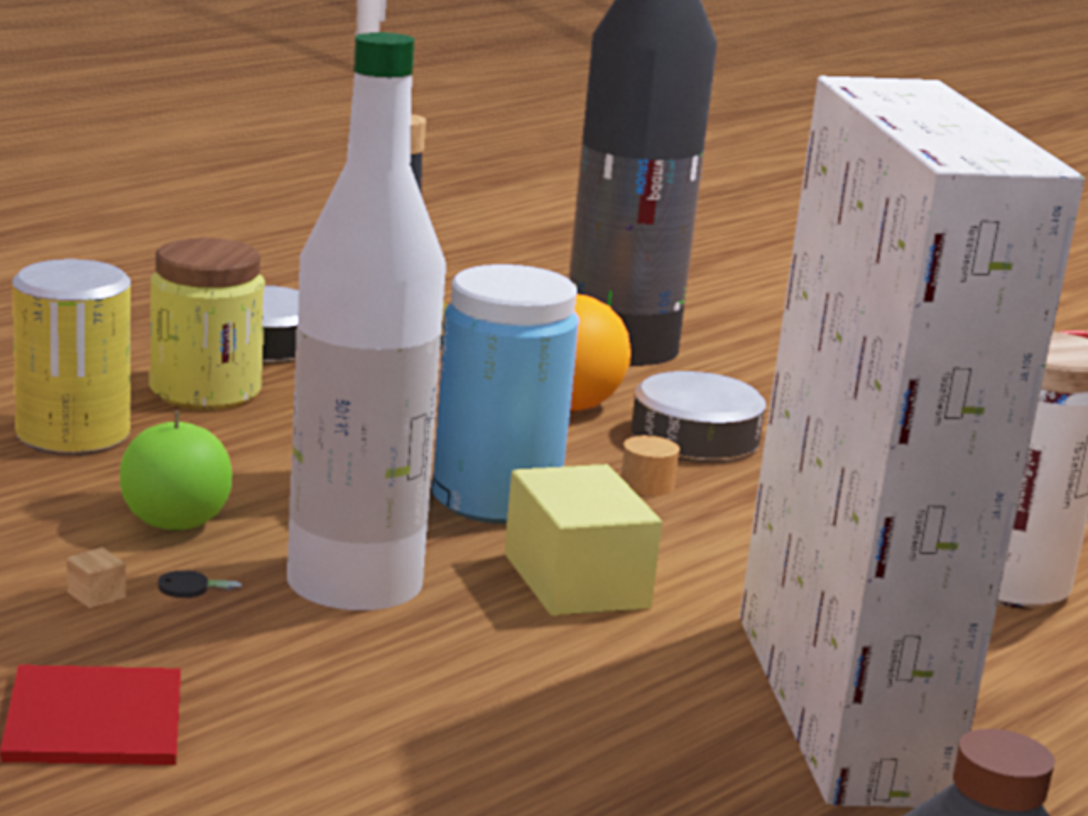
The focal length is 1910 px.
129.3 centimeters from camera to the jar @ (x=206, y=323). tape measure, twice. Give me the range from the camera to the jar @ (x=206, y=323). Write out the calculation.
Distance from the camera = 129.3 cm (given)
There's nothing to calculate: the depth is 129.3 cm.
